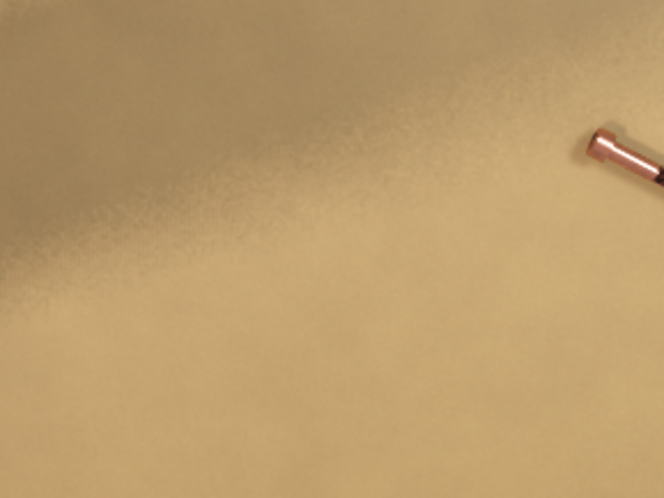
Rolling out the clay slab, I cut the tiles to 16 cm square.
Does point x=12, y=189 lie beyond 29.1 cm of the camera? Yep
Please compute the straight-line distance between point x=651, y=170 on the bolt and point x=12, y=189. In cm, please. 18.9
